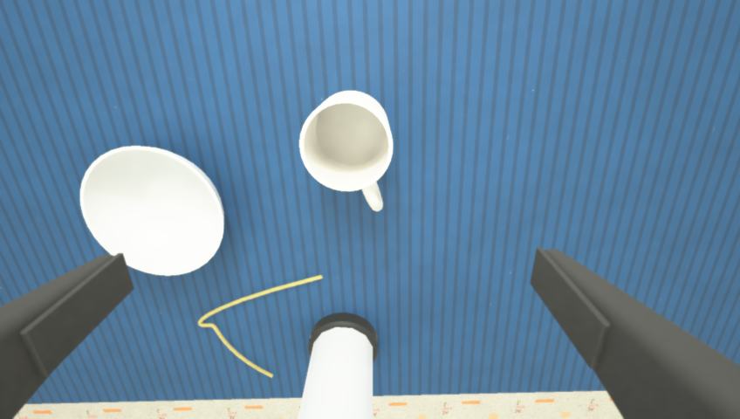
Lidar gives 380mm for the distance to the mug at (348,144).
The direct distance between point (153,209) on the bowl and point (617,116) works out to 500mm.
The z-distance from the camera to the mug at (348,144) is 380mm.
